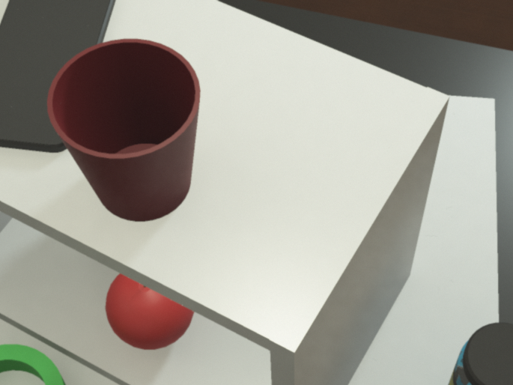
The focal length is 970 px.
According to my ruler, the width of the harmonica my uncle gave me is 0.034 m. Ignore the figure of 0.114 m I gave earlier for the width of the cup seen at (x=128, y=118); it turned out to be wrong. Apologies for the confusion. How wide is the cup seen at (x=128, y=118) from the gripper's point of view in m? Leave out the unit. 0.086
